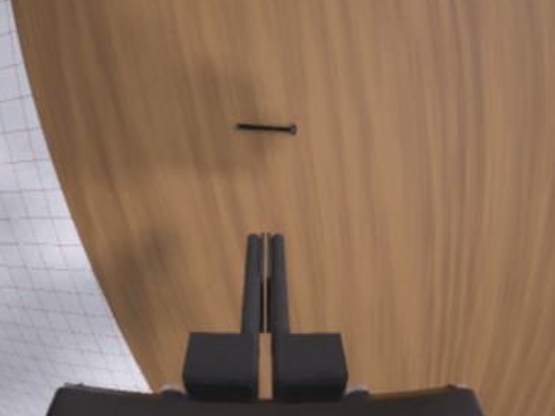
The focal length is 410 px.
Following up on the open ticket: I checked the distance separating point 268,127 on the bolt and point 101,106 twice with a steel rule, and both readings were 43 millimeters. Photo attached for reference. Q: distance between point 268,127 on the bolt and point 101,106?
43 millimeters
